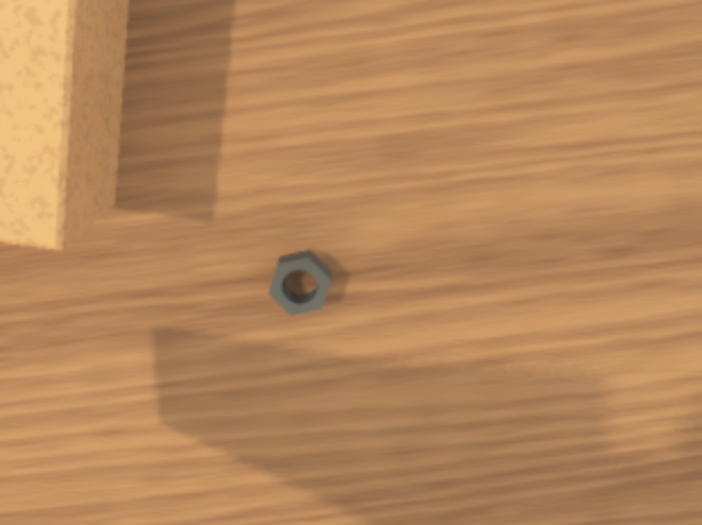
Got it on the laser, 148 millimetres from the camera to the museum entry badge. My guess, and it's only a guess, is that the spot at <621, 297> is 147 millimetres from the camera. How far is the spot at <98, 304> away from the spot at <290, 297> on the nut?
35 millimetres
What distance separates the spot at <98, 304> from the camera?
157 millimetres
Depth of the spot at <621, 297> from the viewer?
155 millimetres
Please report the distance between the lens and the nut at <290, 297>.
153 millimetres
